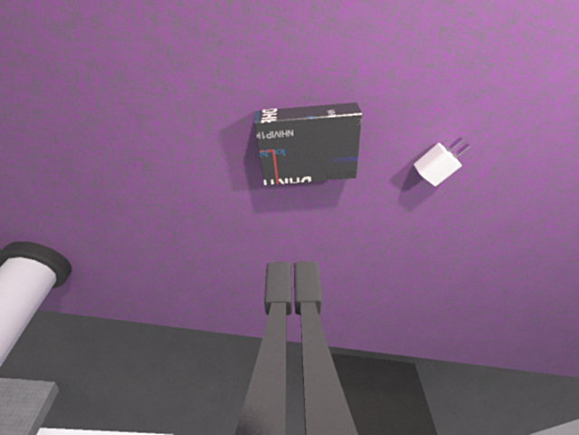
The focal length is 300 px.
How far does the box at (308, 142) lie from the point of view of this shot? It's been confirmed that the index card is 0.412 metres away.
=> Approximately 0.298 metres
